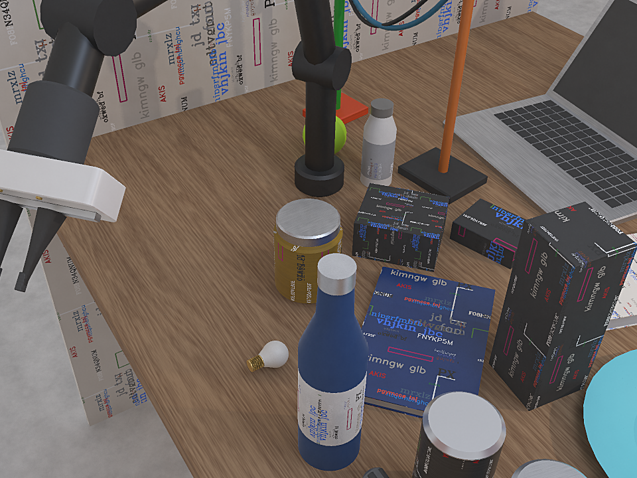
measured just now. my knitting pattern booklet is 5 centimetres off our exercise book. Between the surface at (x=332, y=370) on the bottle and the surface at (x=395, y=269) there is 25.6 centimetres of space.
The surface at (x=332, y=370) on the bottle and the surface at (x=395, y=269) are 25.6 centimetres apart.
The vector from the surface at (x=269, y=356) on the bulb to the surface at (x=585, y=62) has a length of 61.6 centimetres.
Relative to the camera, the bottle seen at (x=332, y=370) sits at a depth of 50.7 centimetres.
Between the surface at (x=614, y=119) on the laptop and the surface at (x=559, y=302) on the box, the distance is 47.6 centimetres.
